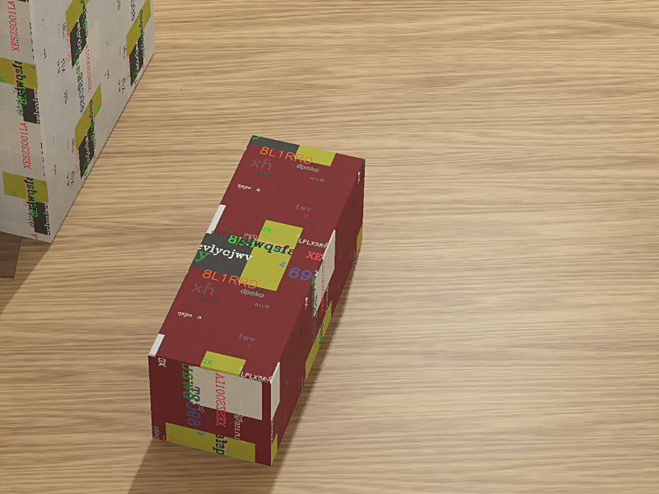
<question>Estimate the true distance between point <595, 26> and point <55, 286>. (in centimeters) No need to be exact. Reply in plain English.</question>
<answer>Approximately 44 cm.</answer>
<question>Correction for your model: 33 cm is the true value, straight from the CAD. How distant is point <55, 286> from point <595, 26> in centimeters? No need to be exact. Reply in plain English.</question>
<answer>It's 33 cm.</answer>
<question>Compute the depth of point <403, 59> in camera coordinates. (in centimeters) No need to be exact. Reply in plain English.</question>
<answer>122 cm from the camera.</answer>
